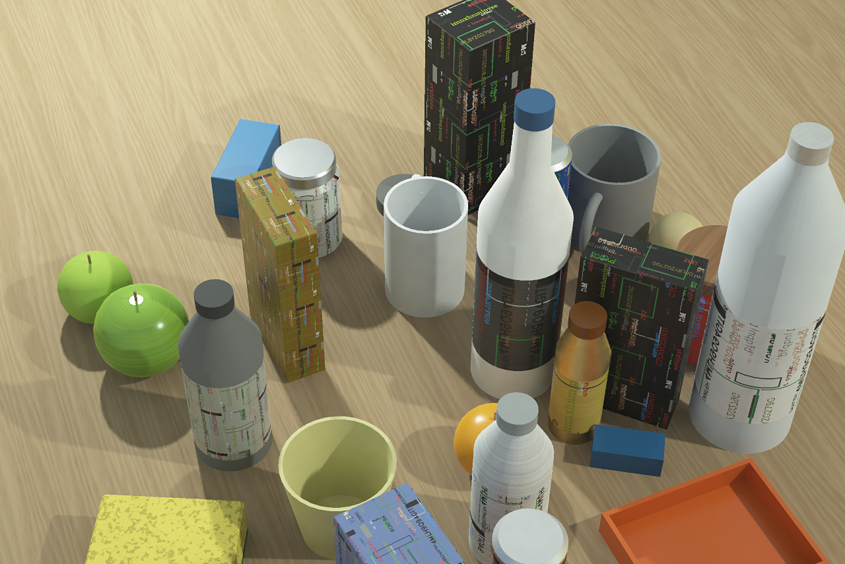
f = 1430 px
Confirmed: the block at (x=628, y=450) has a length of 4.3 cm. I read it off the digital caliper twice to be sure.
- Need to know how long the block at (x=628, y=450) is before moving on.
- 4.3 cm end to end.
